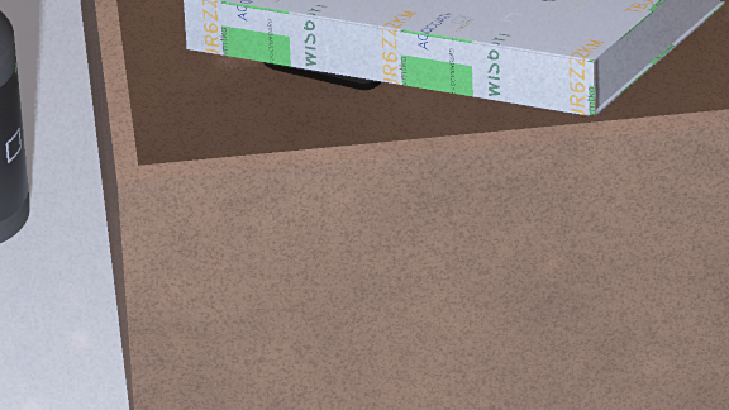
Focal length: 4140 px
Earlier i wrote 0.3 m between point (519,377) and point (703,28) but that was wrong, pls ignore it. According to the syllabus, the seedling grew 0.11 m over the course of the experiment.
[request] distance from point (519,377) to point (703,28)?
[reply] Around 0.37 m, point to point.
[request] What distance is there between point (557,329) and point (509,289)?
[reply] approx 0.04 m
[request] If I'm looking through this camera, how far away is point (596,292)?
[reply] Looks like 2.01 m.
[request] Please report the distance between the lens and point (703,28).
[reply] Point (703,28) sits about 2.35 m away.
